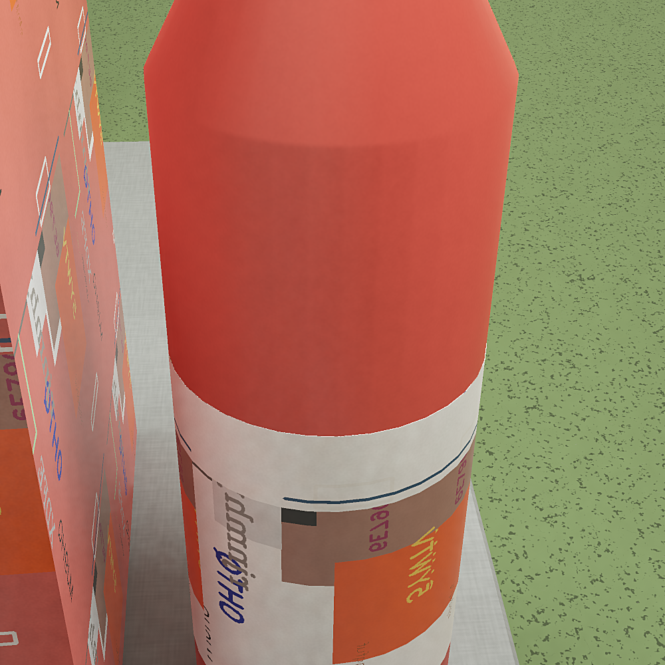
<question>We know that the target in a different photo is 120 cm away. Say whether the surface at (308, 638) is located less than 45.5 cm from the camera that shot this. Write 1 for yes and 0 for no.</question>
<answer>1</answer>
